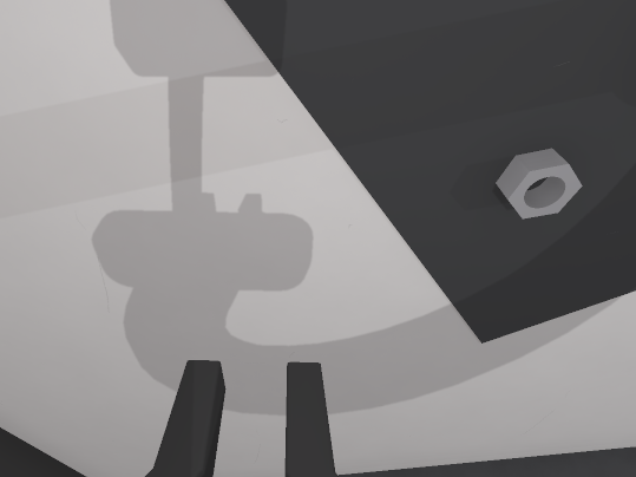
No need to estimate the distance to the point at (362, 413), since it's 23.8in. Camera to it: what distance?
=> You said it's 23.8in.
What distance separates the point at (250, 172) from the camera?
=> The camera is 12.5in from the point at (250, 172).
